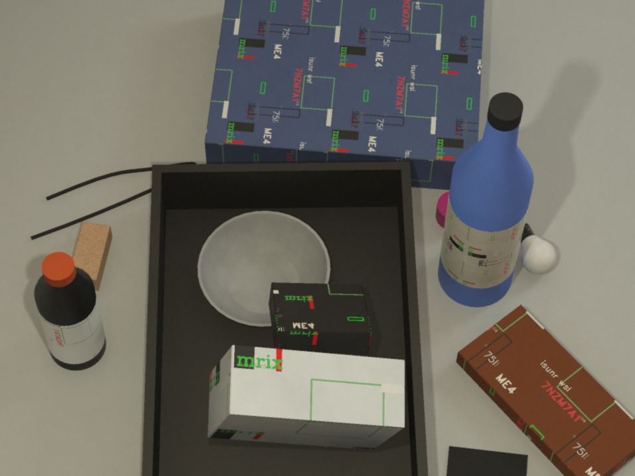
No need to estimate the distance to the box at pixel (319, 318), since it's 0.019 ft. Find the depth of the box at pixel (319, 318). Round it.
About 5 ft, going by the photo. Is 0.019 ft a typo?
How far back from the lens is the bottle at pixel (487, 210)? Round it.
It's about 5 ft away.
